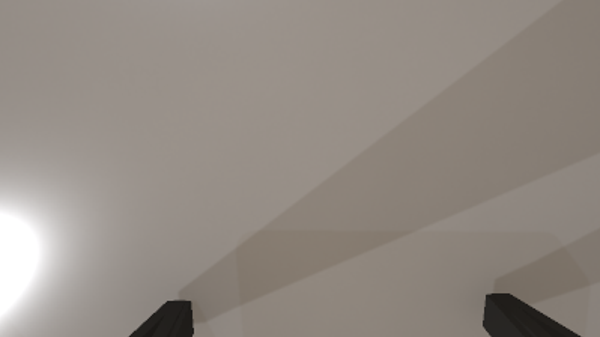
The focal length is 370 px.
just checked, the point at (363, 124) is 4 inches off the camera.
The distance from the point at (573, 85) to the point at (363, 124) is 2 inches.
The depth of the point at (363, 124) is 4 inches.
